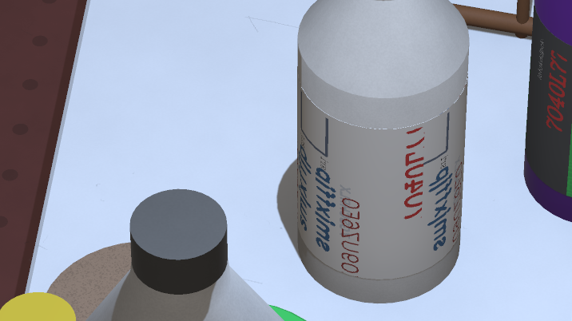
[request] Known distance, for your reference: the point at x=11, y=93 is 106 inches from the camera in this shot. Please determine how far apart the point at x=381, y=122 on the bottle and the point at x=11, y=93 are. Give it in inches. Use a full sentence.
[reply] The Euclidean distance from the point at x=381, y=122 on the bottle to the point at x=11, y=93 measures 50 inches.
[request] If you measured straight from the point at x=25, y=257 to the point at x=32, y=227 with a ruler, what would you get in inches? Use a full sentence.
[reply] A string stretched from the point at x=25, y=257 to the point at x=32, y=227 would measure 1 inch.
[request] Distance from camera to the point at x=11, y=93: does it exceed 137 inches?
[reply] no
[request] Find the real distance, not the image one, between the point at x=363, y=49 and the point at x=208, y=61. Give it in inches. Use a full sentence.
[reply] Taking depth into account, the point at x=363, y=49 and the point at x=208, y=61 are 8 inches apart.
